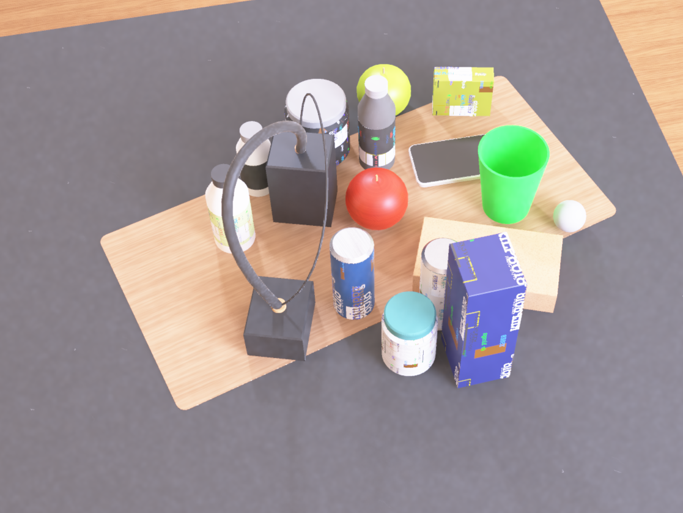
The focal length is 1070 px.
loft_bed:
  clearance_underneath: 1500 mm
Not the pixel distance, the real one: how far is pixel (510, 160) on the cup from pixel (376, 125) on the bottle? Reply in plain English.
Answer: About 187 mm, straight-line.
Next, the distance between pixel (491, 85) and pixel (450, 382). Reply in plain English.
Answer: It comes to 449 mm.
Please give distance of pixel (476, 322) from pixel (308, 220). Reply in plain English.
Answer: Just about 346 mm.
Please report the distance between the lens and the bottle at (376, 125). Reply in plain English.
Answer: I'd estimate 1426 mm.
